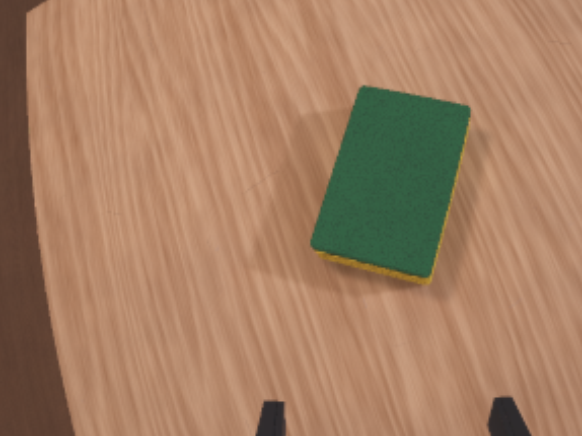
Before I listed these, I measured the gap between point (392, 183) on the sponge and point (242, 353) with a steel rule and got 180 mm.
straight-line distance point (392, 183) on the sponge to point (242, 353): 180 mm
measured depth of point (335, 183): 417 mm
